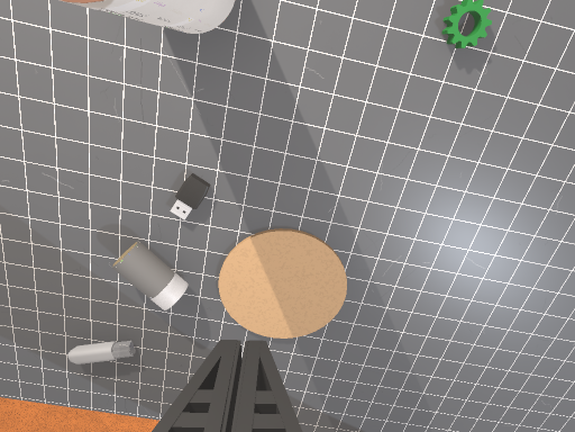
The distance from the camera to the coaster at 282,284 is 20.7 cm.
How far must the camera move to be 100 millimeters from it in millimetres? 107 millimeters
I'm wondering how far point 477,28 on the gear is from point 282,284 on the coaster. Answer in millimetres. approximately 157 millimeters
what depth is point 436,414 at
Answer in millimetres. approximately 256 millimeters
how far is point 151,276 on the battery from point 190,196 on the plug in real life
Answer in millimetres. approximately 48 millimeters
